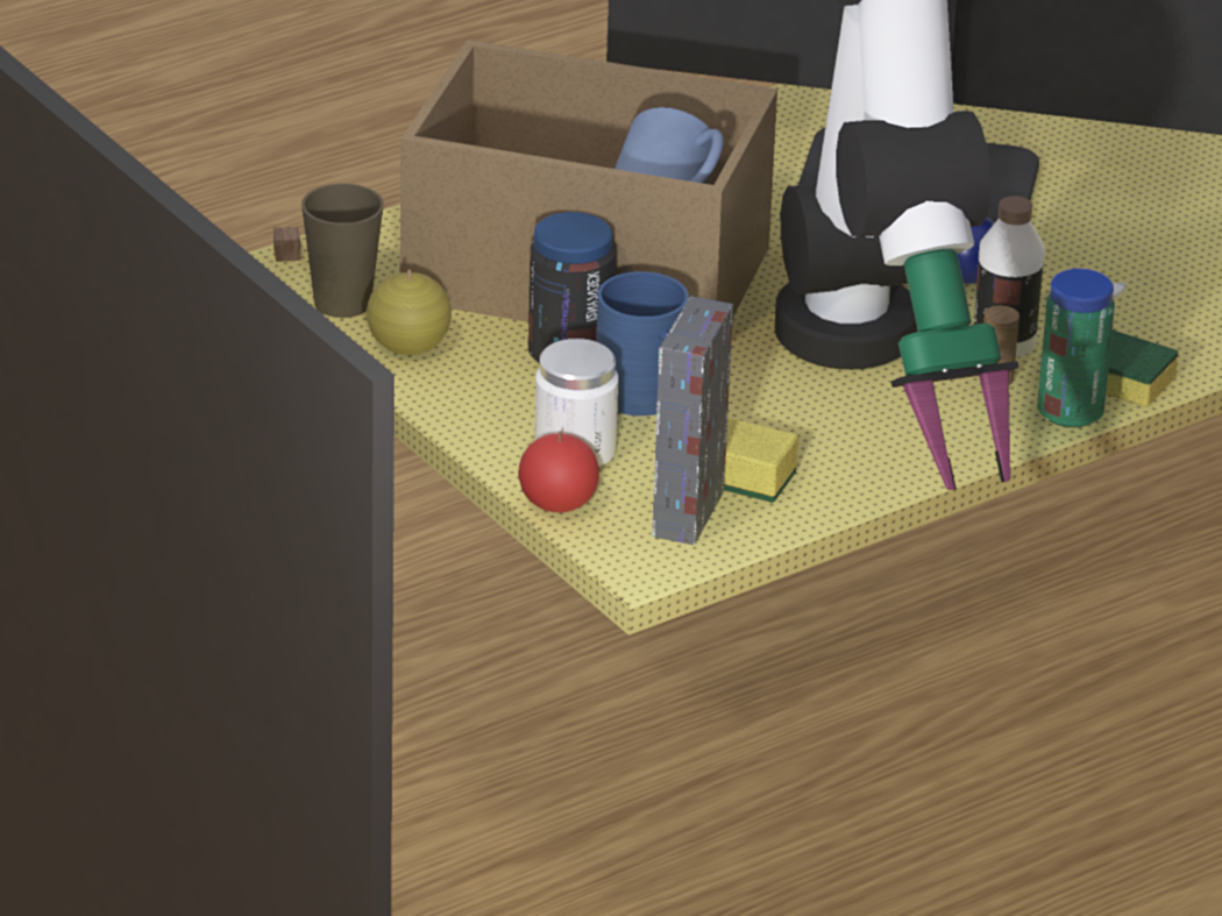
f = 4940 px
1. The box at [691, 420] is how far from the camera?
13.7 feet.
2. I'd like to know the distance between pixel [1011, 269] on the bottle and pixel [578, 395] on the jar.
1.4 feet.
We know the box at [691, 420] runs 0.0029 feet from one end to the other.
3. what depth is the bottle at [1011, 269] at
14.6 feet.
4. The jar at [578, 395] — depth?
14 feet.
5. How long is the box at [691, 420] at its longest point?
I think there's been a mix-up: it looks like 0.7 feet, not 0.0029 feet.
